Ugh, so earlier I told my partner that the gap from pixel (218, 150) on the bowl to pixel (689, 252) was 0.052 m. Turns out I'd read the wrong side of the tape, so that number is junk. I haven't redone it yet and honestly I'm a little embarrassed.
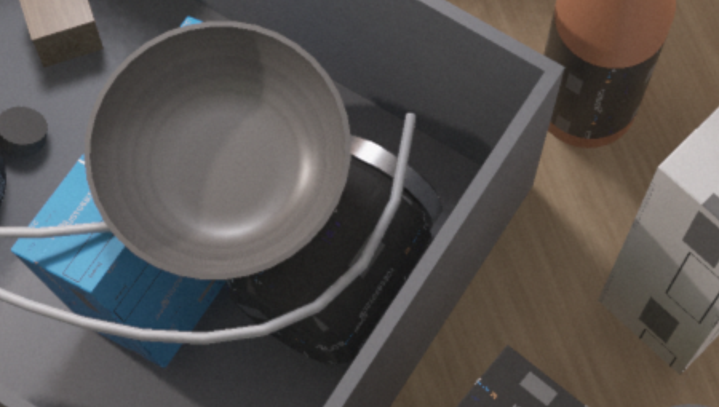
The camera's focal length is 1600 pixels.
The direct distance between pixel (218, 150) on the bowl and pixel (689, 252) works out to 0.257 m.
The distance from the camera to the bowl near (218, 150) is 0.872 m.
